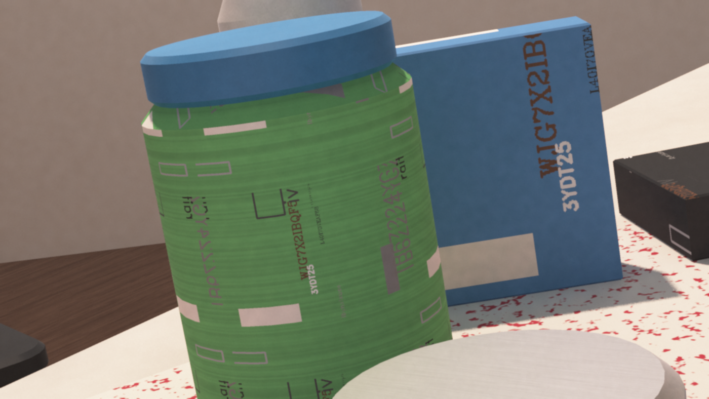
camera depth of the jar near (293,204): 36 cm
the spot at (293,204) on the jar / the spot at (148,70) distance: 6 cm
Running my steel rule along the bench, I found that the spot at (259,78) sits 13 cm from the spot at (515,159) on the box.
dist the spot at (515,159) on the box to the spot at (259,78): 13 cm
